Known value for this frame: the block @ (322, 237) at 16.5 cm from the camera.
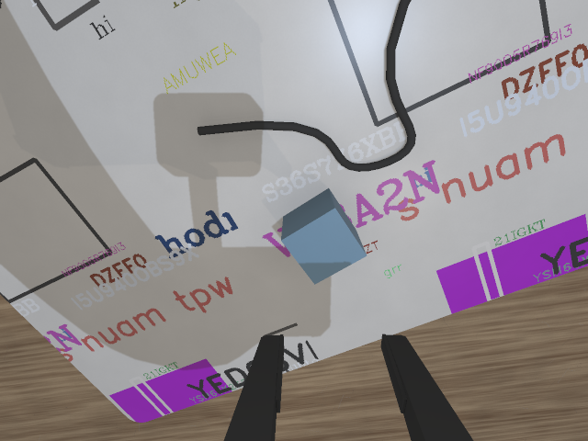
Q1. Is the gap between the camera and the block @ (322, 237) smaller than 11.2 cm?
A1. No

